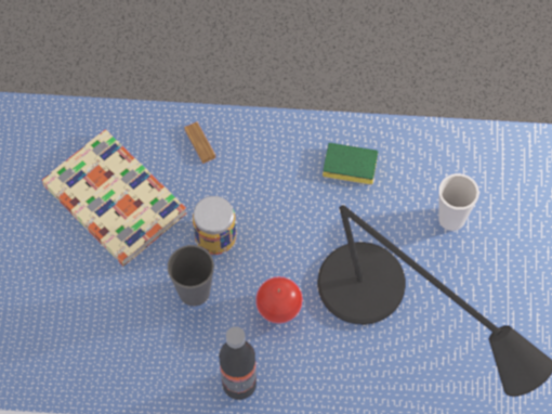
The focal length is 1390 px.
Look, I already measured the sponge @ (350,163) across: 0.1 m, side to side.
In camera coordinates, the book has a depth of 2.7 m.
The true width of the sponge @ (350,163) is 0.1 m.
